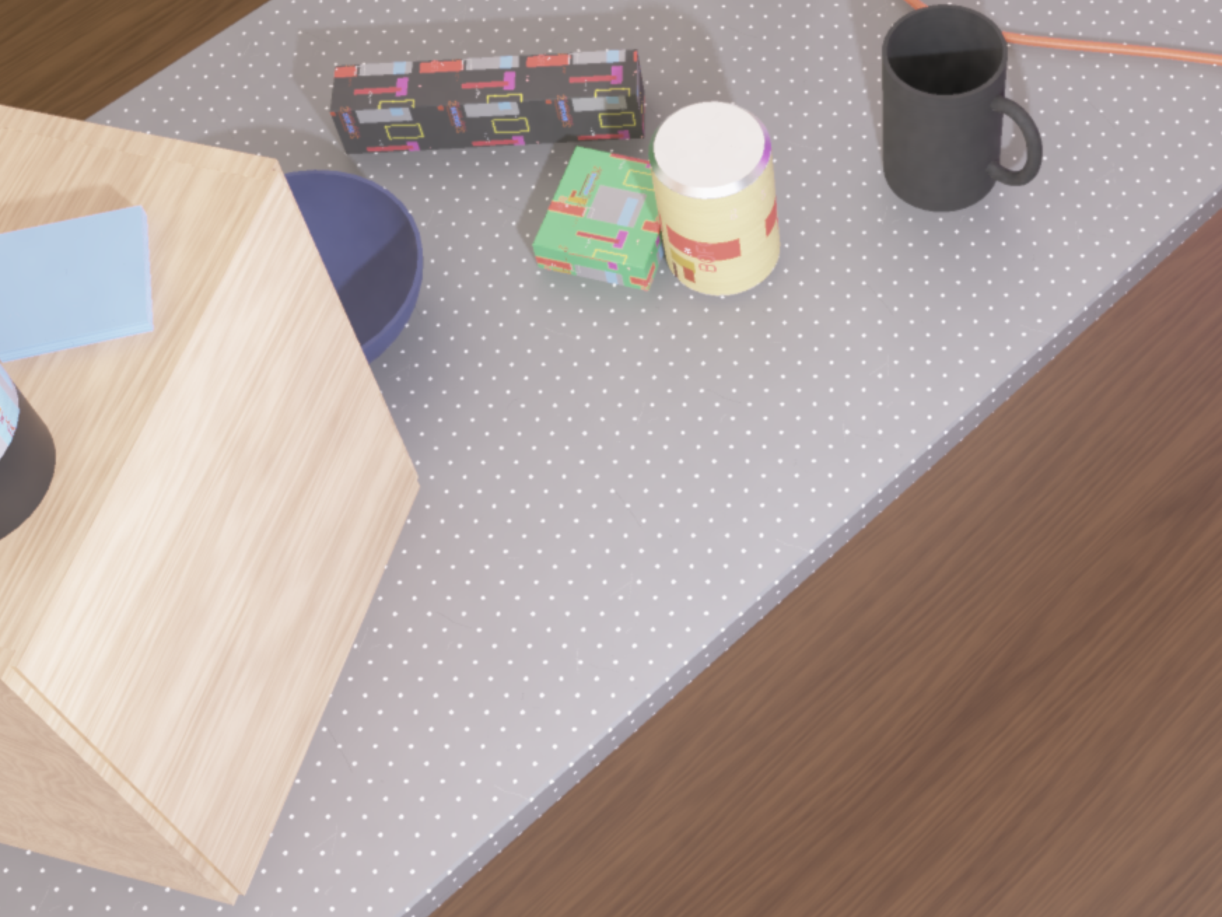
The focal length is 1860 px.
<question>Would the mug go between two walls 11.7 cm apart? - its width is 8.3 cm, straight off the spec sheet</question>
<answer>Yes.</answer>
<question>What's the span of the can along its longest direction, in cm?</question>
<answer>12.4</answer>
